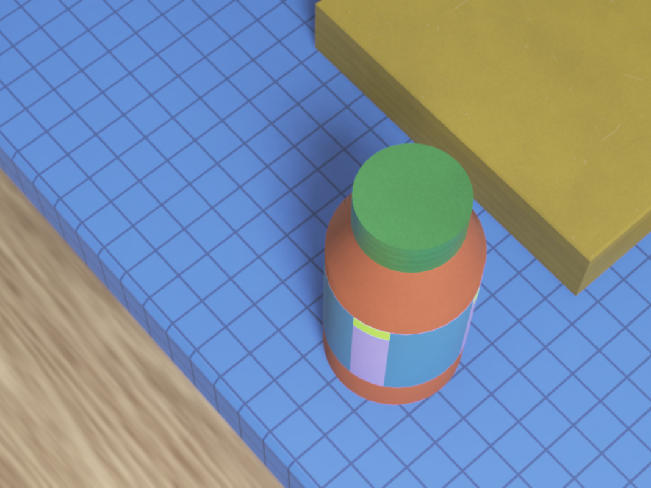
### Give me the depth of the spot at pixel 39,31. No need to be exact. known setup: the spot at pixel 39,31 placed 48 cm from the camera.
48 cm

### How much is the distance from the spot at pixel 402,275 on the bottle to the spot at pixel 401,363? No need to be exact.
Roughly 4 cm

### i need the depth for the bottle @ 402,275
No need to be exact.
Roughly 36 cm

